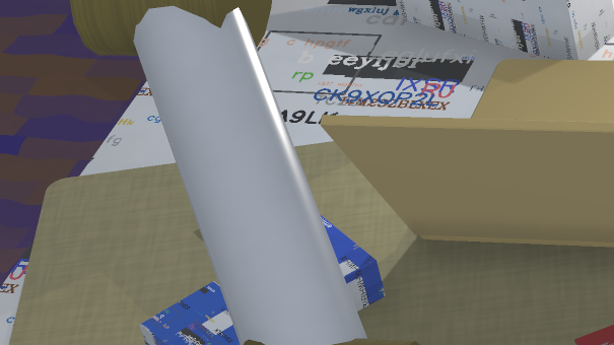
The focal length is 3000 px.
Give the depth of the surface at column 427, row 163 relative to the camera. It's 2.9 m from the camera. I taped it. 2.9 m
